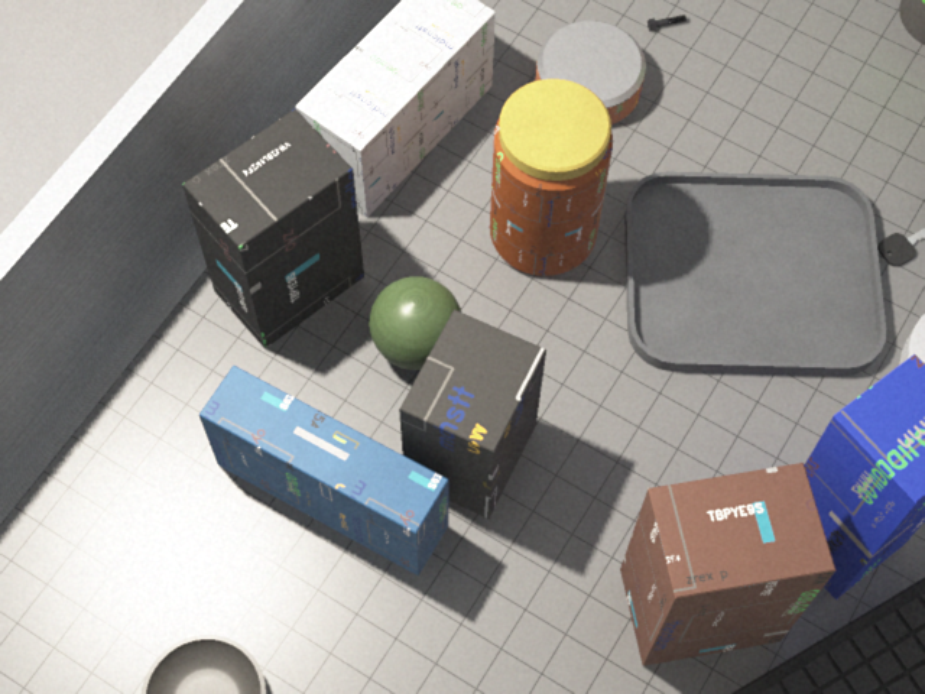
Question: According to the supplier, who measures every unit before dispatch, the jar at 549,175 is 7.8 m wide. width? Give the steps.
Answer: 7.8 m can't be right, so I'll go by the picture.
Distance ≈ 101.9 cm
Opposite edges: (493, 174), (606, 180)
Apparent size = √((606 - 493)² + (180 - 174)²) = 113 px
Focal length ≈ 1480 px
Physical size = distance × apparent size / focal length = 101.9 × 113 / 1480 = 7.8 cm
